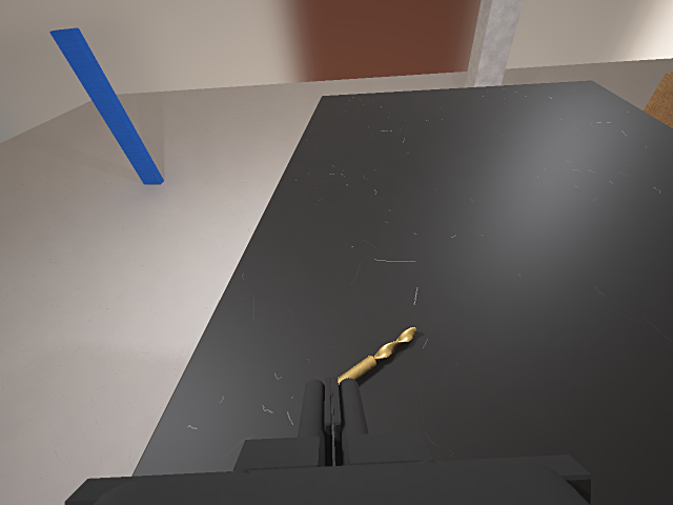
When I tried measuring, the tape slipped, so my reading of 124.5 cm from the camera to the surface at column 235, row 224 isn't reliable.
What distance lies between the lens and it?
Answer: 191.2 cm
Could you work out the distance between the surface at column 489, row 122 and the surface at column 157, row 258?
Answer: 182.9 cm
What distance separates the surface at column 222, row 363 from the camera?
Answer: 23.2 cm
